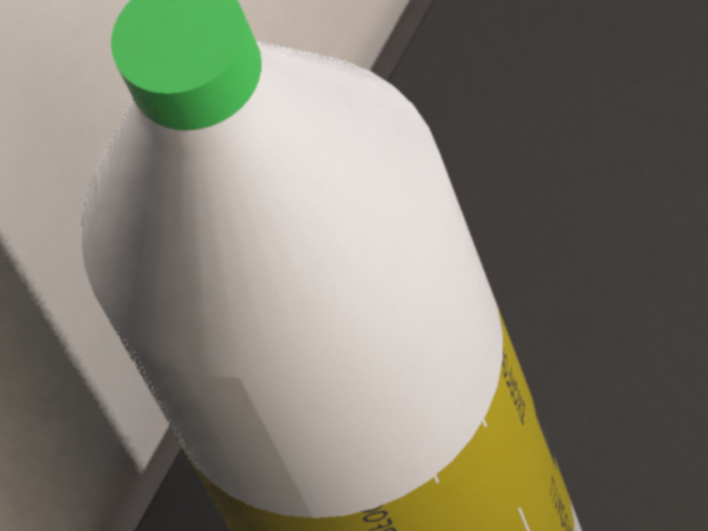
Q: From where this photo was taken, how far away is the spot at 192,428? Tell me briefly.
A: The spot at 192,428 is at a depth of 88.5 centimetres.
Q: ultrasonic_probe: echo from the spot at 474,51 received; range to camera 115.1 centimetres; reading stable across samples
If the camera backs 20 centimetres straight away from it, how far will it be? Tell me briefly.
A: It works out to 135.1 centimetres.
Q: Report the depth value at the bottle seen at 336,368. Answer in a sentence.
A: The camera is separated from the bottle seen at 336,368 by 84.6 centimetres.
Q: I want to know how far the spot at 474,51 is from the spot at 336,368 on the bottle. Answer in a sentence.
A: From the spot at 336,368 on the bottle to the spot at 474,51 it is 32.1 centimetres.
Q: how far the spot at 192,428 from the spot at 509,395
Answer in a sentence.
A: The vector from the spot at 192,428 to the spot at 509,395 has a length of 9 centimetres.
